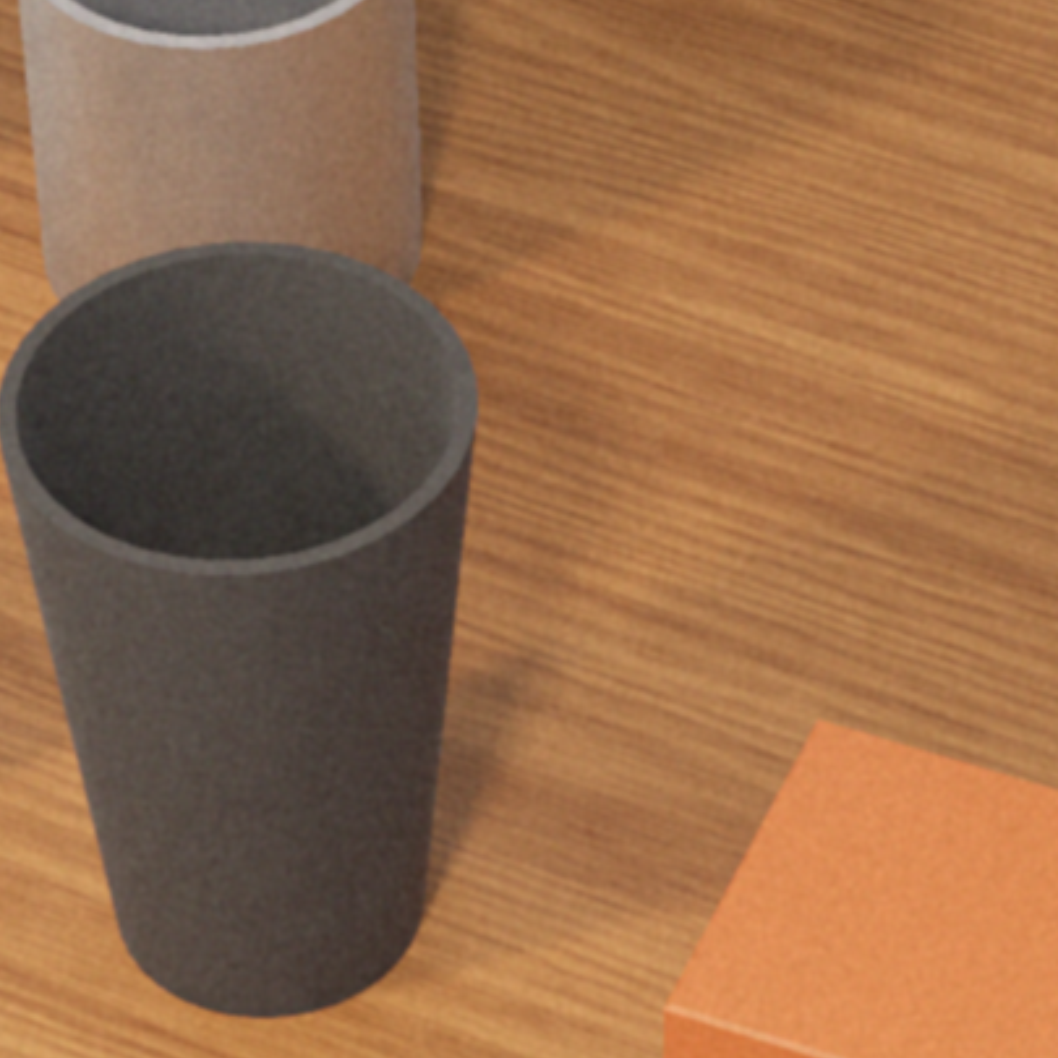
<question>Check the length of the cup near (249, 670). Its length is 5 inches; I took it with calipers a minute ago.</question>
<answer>5 inches</answer>
